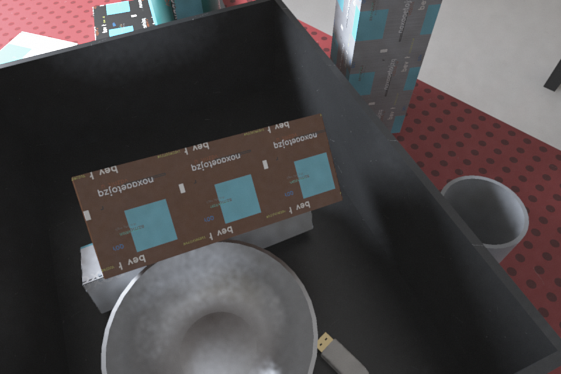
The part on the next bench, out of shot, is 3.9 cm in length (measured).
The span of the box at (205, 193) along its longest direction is 16.1 cm.
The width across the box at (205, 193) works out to 6.2 cm.
